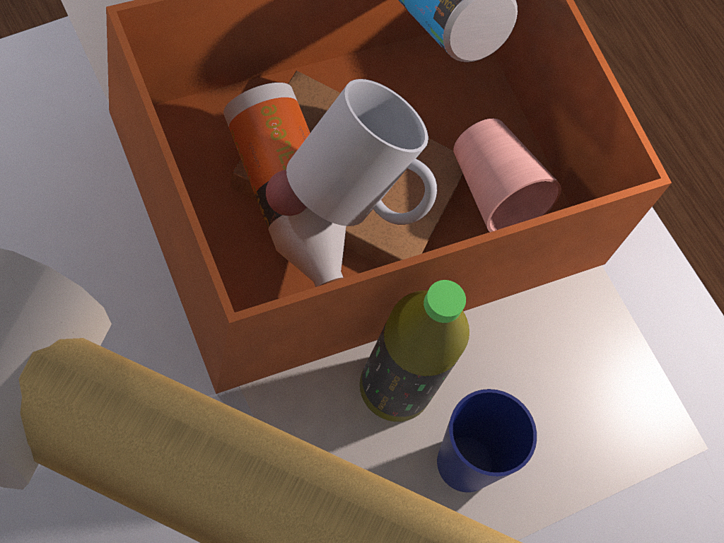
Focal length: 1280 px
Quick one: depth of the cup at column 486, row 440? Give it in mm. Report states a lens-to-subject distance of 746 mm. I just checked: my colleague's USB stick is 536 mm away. 746 millimetres
